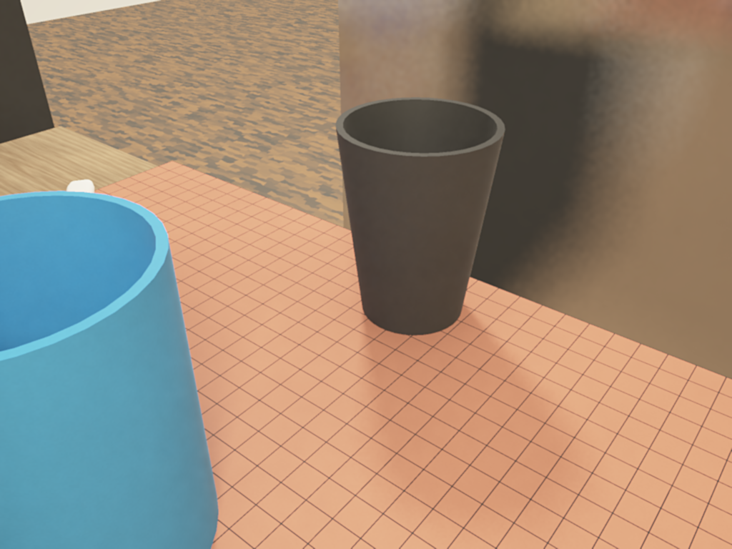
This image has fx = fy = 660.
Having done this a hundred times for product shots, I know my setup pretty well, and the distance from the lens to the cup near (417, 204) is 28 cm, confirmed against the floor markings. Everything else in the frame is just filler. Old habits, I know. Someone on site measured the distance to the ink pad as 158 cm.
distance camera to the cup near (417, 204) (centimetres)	28
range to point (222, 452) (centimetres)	27
